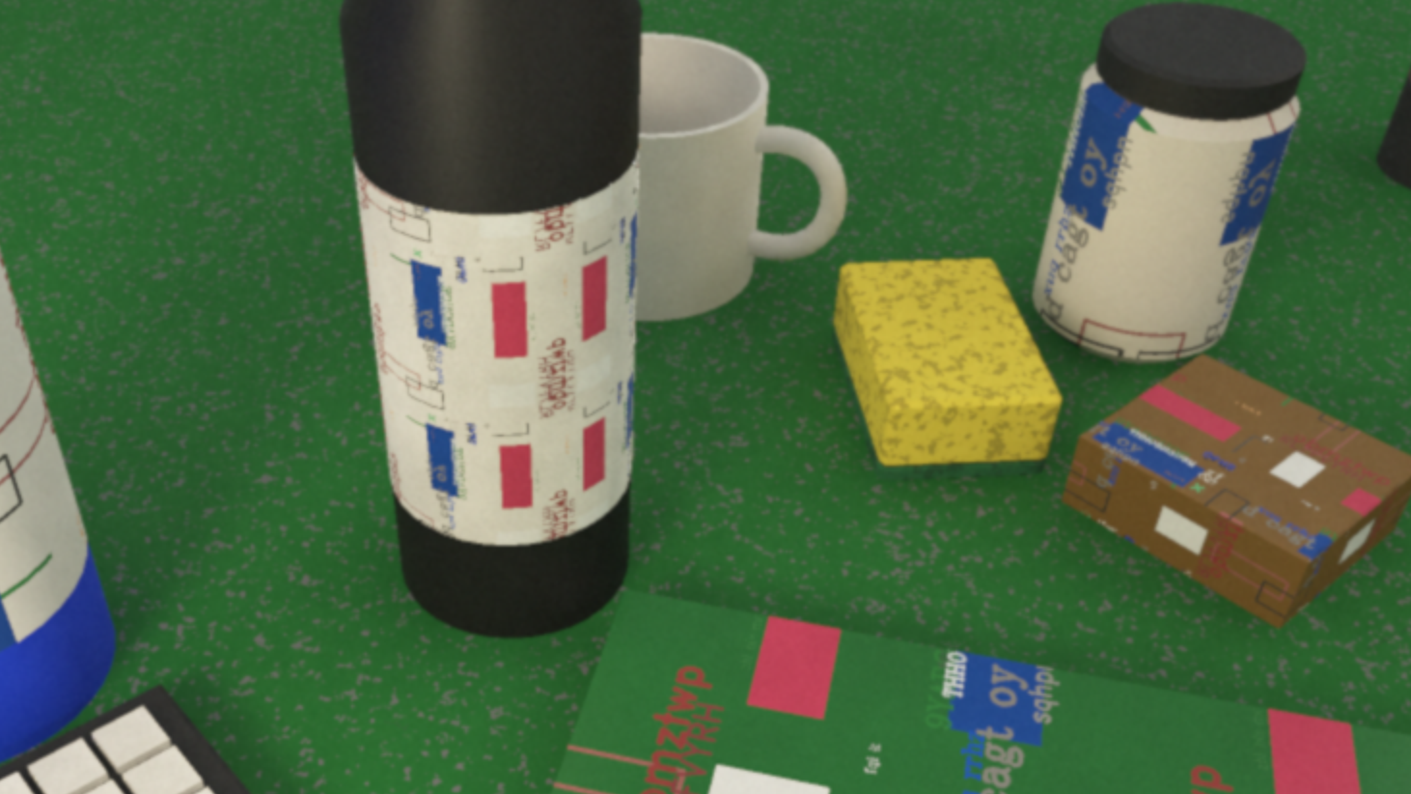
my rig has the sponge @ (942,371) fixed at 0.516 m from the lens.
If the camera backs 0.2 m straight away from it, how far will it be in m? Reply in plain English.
That comes to 0.716 m.
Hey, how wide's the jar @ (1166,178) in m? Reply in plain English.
0.073 m wide.
